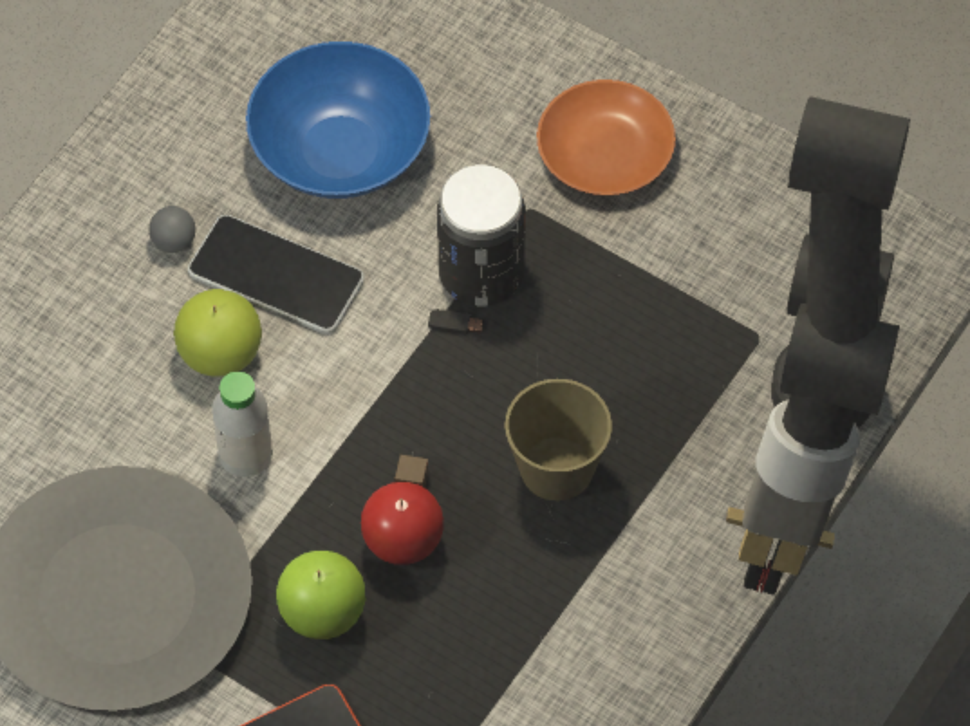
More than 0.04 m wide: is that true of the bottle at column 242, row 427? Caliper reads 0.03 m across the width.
No
